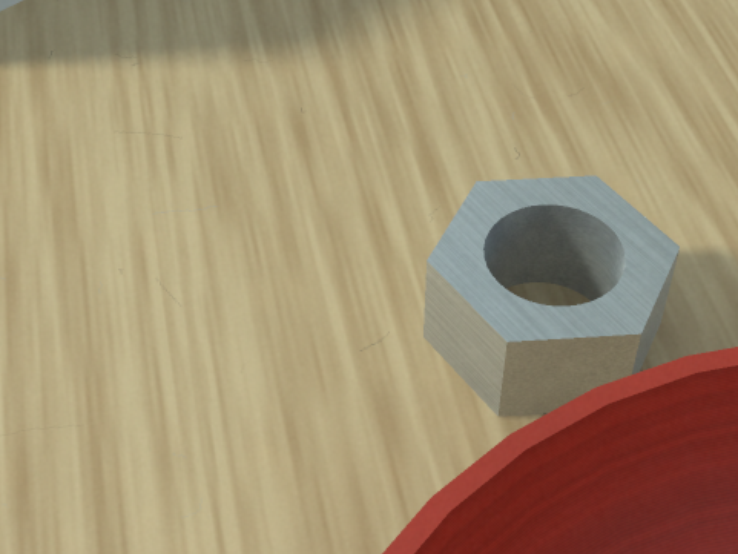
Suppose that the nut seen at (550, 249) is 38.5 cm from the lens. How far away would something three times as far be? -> 115.5 cm.
